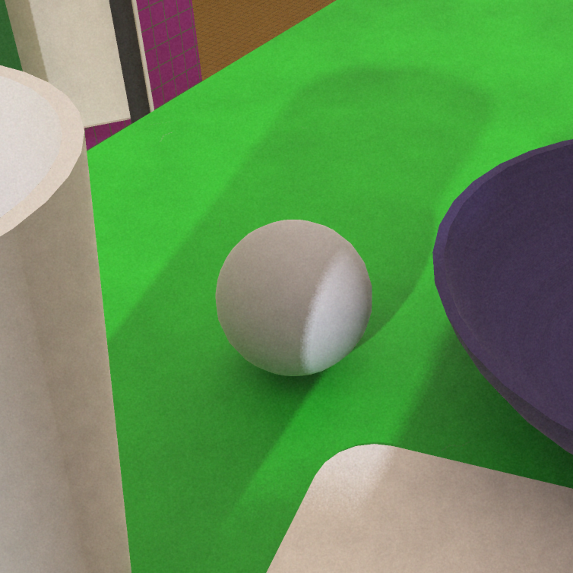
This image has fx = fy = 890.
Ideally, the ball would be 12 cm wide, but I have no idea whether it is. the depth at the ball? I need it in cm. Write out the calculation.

Actual size ≈ 4.1 cm
Endpoints: (216, 297), (371, 297)
Apparent size = 371 - 216 = 155 px
Depth = focal length · actual size / apparent size = 890 · 4.1 / 155 = 23.5 cm
